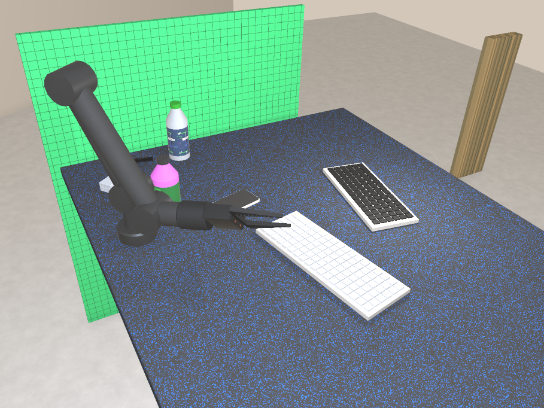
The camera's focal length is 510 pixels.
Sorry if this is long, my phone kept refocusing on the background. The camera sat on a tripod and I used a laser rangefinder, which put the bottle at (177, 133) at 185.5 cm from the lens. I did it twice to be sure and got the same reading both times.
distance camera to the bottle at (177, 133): 185.5 cm
